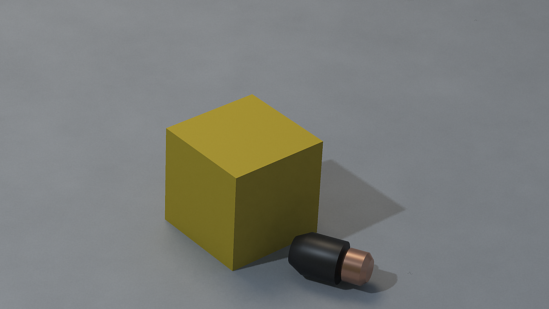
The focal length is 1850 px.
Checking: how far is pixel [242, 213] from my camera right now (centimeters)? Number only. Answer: 87.9
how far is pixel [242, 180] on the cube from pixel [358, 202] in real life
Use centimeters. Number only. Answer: 9.9
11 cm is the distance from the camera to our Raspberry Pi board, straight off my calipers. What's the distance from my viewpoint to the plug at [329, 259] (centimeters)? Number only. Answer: 87.6
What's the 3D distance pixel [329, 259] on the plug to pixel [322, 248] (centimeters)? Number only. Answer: 0.7
